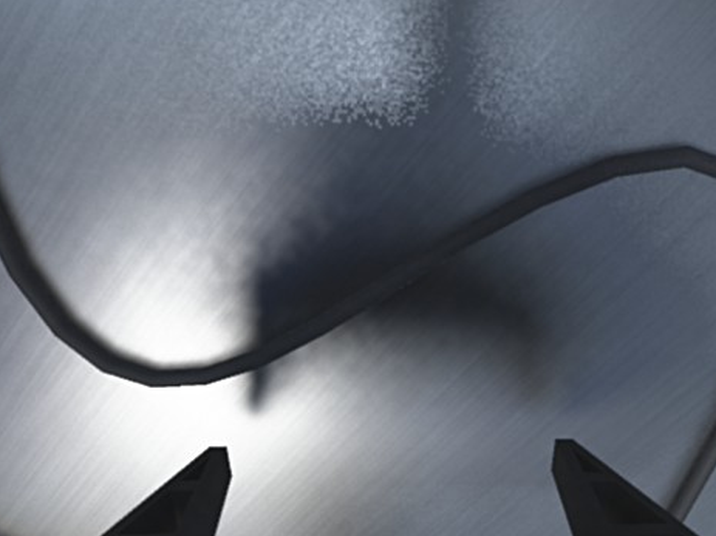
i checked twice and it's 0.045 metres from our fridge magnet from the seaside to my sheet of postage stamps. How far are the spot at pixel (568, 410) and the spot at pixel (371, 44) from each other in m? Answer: They're about 0.099 m apart.
